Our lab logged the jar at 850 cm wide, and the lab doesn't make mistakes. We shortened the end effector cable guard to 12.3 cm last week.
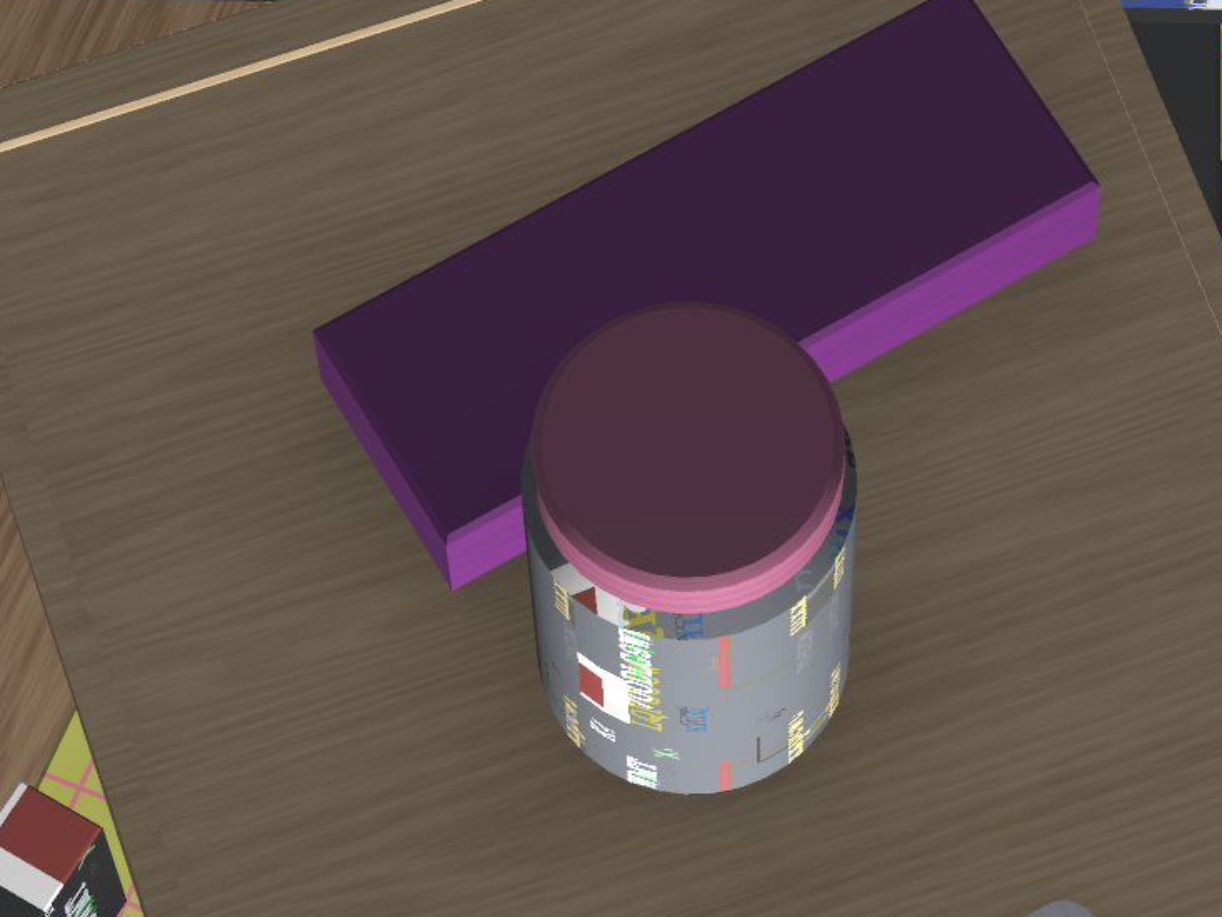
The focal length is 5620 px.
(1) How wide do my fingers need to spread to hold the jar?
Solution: Roughly 6.1 cm. The 850 cm figure must have the wrong number or unit.
